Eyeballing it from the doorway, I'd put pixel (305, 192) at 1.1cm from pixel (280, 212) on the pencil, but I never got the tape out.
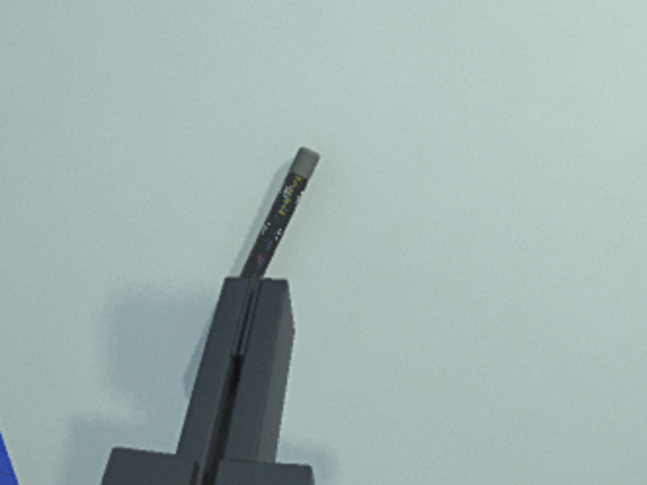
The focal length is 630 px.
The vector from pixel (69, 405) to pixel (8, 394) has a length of 3.9cm.
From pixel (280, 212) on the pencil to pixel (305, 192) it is 1.4cm.
